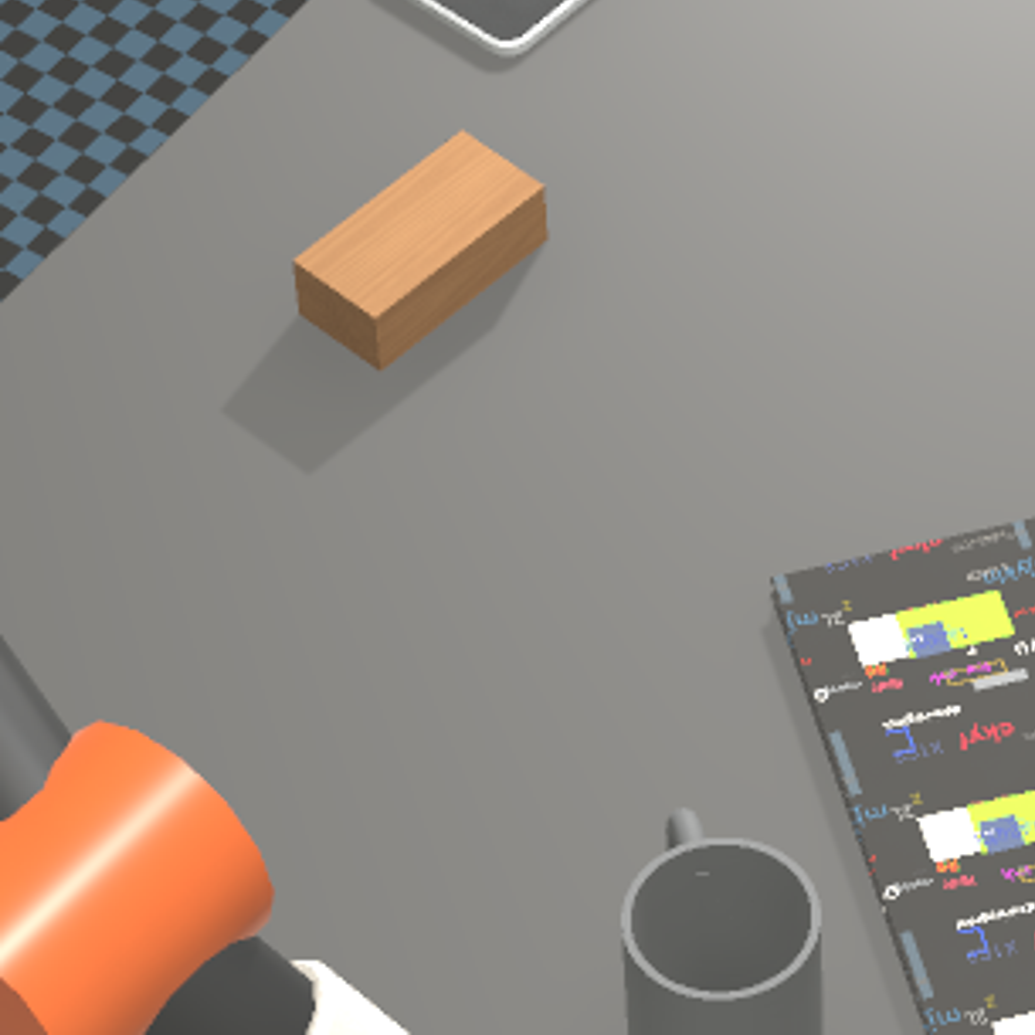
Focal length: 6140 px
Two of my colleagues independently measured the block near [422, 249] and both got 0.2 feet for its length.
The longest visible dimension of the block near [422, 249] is 0.2 feet.
